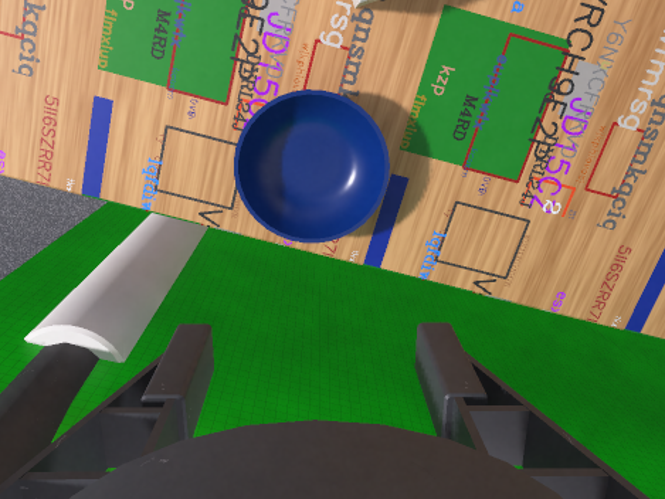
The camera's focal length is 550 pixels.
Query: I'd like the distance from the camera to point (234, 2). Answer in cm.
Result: I'd say 34.9 cm.
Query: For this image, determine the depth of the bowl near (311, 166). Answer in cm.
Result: Close to 38.3 cm.
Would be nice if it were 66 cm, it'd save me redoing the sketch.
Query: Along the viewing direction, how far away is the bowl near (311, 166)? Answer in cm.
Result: 38.3 cm, roughly.
